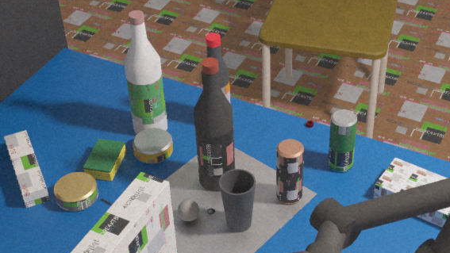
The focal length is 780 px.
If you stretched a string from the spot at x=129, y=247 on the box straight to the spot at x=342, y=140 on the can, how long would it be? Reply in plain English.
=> It's about 56.5 centimetres.
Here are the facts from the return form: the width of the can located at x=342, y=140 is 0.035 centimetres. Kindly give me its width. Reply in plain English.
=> Roughly 5.3 centimetres. The 0.035 centimetres figure must have the wrong number or unit.
